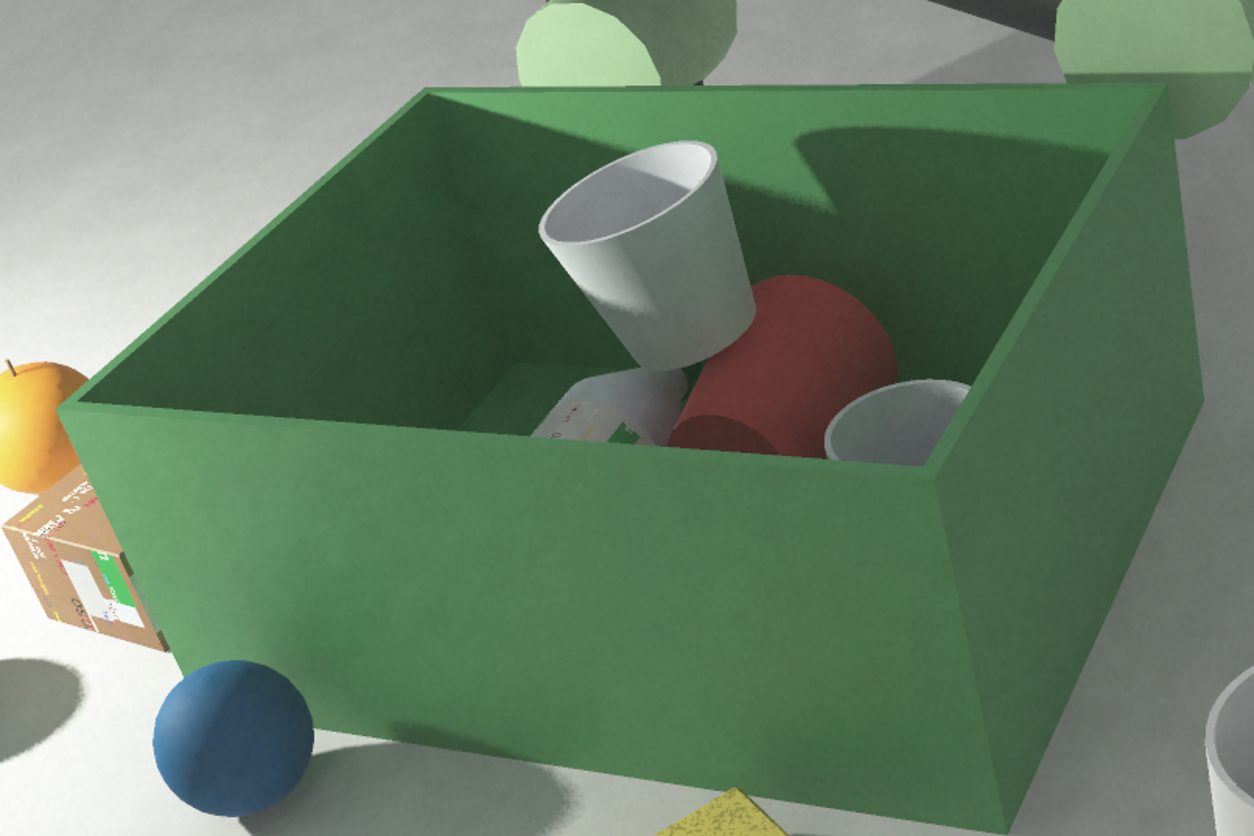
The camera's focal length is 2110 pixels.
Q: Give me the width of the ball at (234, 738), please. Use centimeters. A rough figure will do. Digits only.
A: 6
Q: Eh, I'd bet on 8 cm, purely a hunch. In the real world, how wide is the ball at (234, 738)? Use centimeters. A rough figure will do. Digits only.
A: 6
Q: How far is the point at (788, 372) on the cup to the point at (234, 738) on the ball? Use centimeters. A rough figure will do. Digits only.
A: 29
